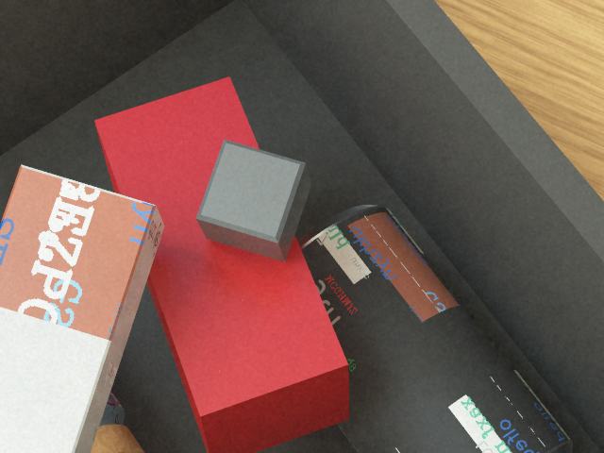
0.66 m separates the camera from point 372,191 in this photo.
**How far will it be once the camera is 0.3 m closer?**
0.36 m

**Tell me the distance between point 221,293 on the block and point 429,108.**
approximately 0.094 m

